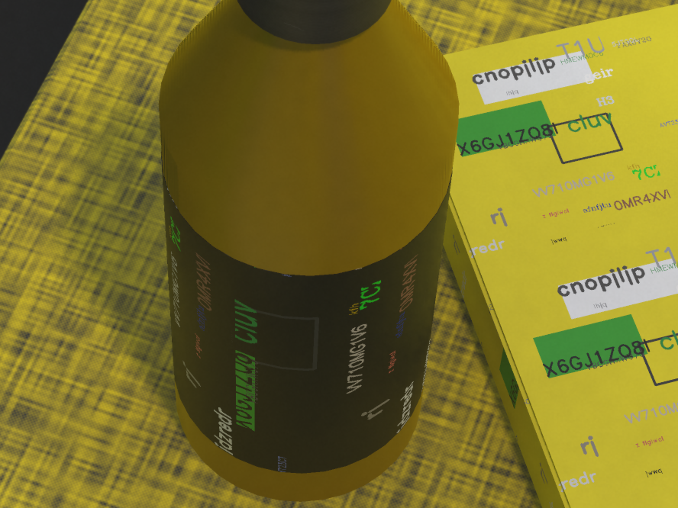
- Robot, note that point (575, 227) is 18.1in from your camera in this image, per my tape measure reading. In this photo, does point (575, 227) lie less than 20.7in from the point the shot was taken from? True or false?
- True.
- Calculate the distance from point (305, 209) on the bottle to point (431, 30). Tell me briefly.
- I get 6.1in.
